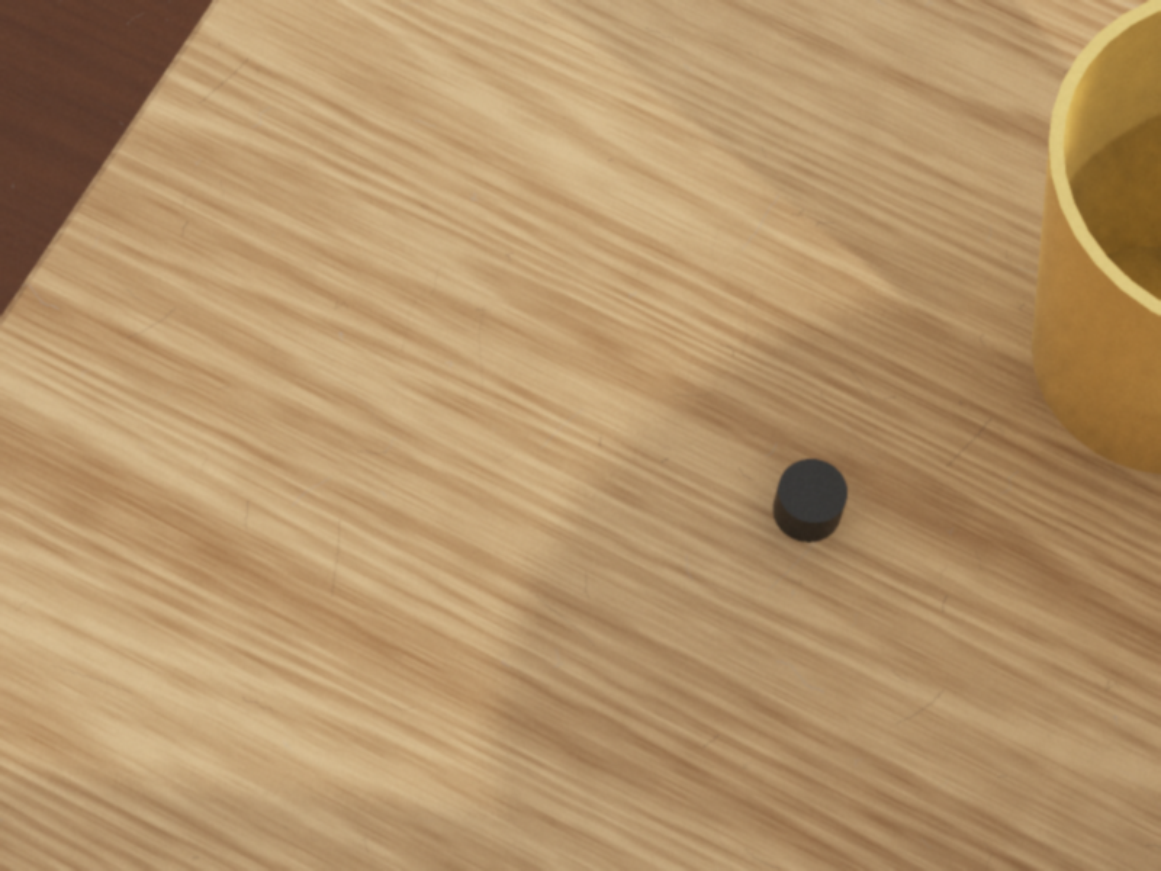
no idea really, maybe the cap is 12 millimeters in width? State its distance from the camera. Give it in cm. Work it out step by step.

True size ≈ 1.6 cm
Edges: (776, 489), (842, 511)
Size in the image = √((842 − 776)² + (511 − 489)²) = 70 px
Focal length ≈ 3470 px
Distance = focal length × true size ÷ size in the image = 3470 × 1.6 ÷ 70 = 79.3 cm
